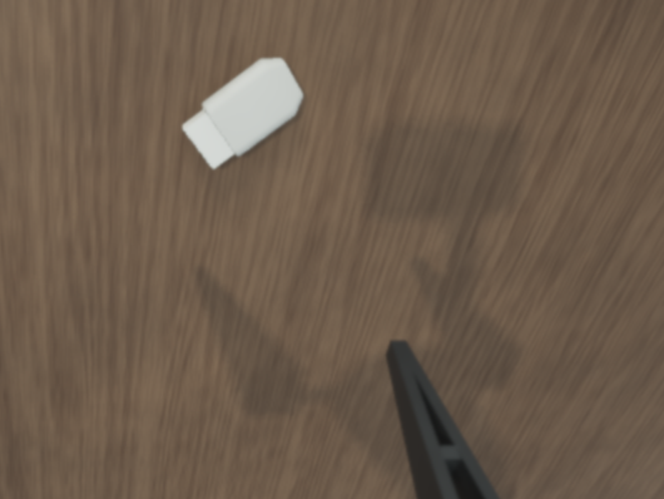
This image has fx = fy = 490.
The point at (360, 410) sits 28.6cm from the camera.
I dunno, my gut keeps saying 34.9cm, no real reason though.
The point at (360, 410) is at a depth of 28.6cm.
